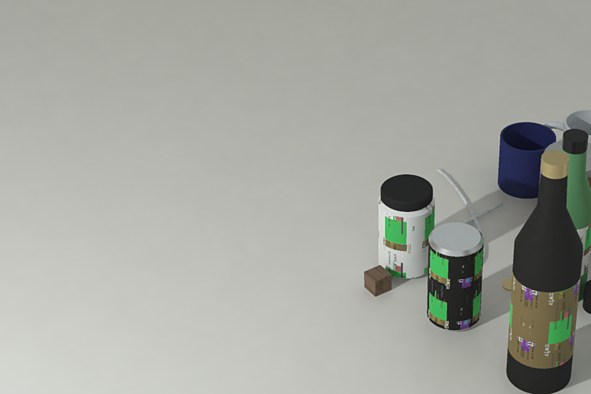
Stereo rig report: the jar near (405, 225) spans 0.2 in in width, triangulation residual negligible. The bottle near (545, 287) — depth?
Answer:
5 ft
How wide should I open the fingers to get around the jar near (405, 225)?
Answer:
I think there's been a mix-up: it looks like 0.2 ft, not 0.2 in.
